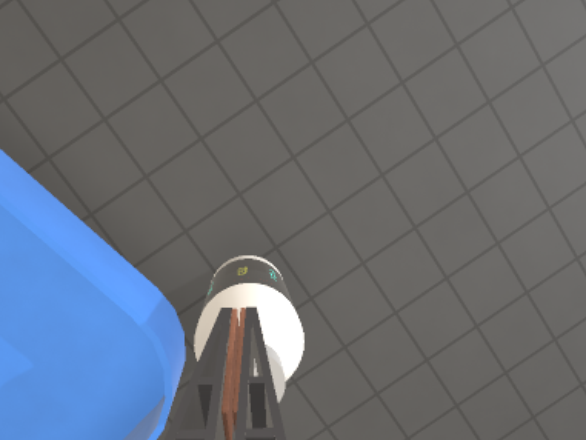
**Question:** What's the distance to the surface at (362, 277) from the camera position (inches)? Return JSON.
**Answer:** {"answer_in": 14}

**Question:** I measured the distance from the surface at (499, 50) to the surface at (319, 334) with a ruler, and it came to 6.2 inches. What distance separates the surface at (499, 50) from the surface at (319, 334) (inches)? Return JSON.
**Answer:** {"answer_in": 6.2}

